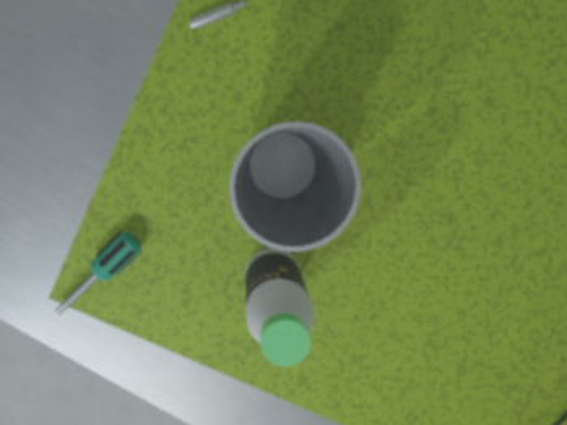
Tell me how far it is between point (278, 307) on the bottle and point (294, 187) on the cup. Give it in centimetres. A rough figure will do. 13 centimeters
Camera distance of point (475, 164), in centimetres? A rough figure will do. 51 centimeters
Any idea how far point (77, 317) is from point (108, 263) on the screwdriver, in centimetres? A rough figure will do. 7 centimeters
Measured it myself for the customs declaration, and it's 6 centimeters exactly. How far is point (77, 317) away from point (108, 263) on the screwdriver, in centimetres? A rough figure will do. 6 centimeters
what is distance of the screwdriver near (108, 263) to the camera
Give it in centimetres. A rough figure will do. 44 centimeters
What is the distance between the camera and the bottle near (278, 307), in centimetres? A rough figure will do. 36 centimeters
